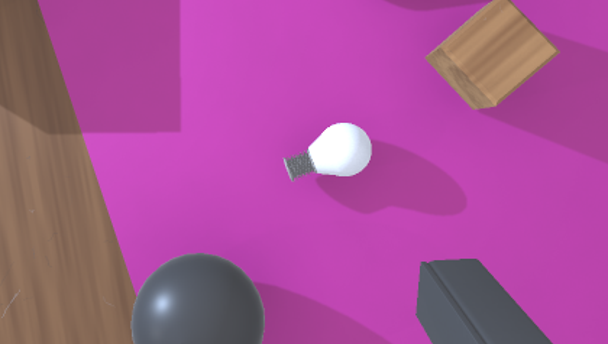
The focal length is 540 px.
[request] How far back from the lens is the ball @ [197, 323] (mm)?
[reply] 203
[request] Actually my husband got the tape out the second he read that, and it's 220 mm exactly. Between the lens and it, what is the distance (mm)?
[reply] 220
